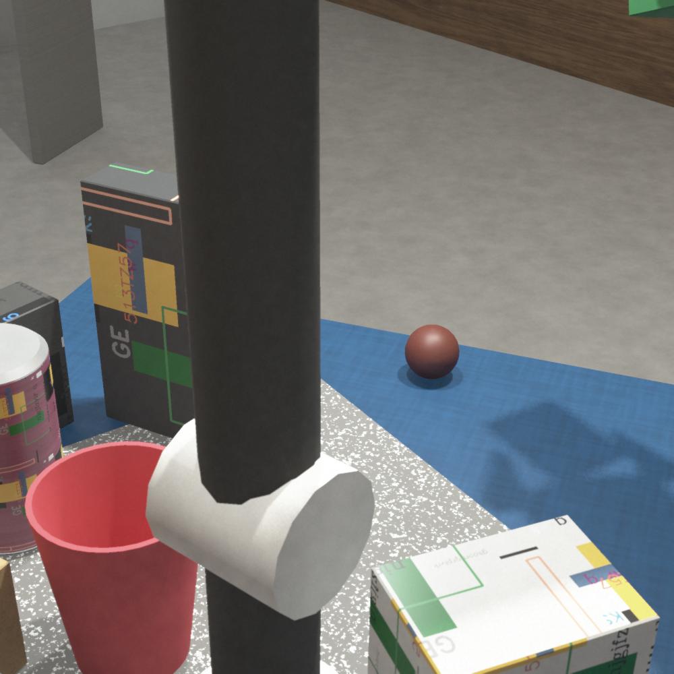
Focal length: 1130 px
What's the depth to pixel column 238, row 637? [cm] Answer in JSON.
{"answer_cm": 46.3}
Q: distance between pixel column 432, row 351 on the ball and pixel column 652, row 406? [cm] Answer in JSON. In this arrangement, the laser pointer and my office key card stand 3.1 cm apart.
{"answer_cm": 16.1}
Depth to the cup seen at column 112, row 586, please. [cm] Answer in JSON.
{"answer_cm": 52.1}
